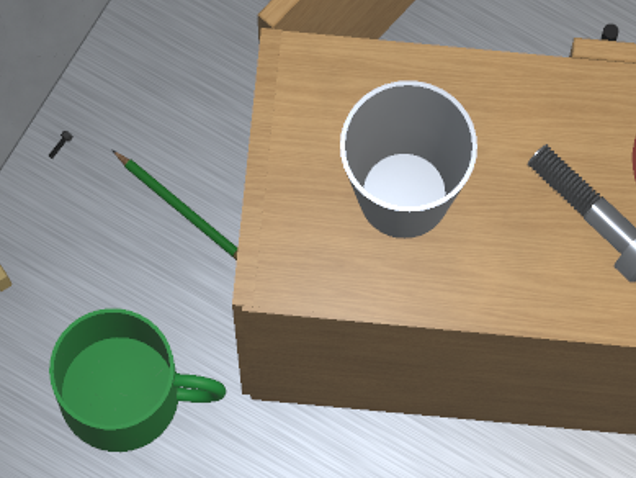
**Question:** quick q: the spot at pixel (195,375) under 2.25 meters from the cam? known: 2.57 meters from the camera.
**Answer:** no

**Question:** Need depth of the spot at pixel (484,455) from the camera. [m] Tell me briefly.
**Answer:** 2.63 meters.

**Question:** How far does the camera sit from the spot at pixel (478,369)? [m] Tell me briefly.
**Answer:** 2.46 meters.

